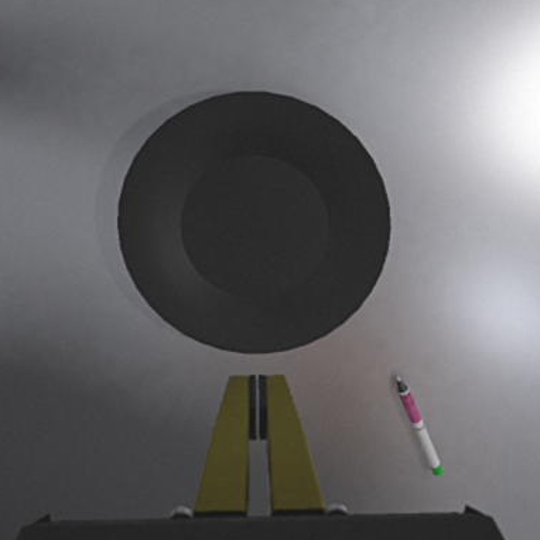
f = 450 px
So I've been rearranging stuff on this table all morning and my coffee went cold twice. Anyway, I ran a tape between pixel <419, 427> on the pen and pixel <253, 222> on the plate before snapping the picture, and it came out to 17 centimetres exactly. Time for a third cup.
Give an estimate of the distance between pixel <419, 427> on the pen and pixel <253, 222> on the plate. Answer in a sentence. I get 17 centimetres.
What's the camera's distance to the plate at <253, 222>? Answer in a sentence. It's 24.2 centimetres away.
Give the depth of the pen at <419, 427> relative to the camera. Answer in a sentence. That's 28.8 centimetres.
